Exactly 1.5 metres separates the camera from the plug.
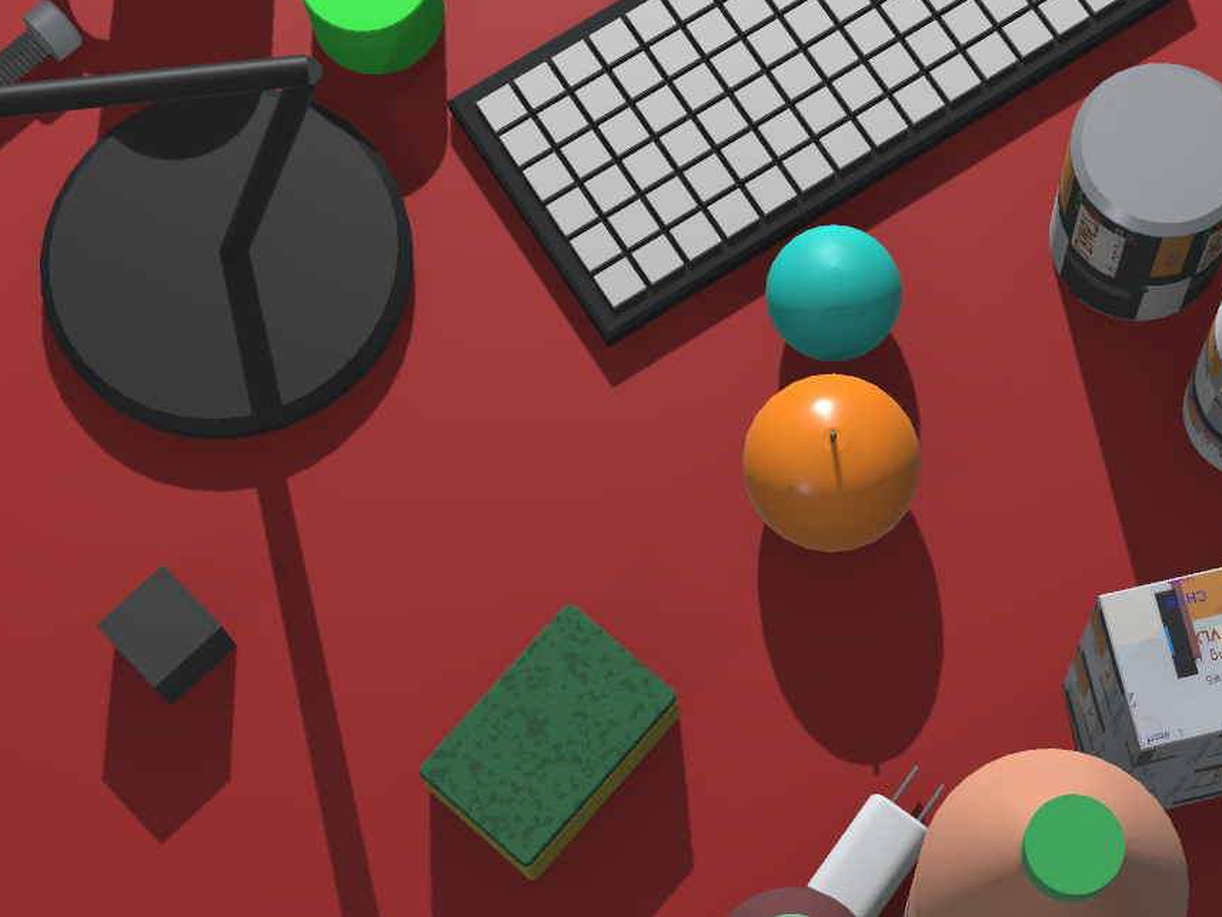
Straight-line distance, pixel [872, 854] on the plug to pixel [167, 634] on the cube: 0.4 metres.
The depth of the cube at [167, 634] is 1.5 metres.
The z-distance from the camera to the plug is 1.5 metres.
